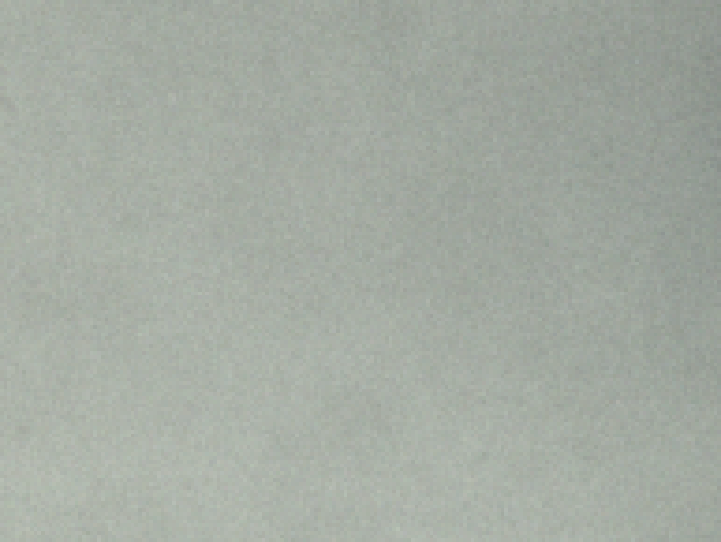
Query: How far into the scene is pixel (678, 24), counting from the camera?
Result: roughly 22.6 cm
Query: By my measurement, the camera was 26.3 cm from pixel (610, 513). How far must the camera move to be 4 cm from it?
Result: 22.3 cm
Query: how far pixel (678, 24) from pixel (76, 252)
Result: roughly 12.2 cm
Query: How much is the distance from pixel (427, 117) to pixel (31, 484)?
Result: roughly 11.6 cm
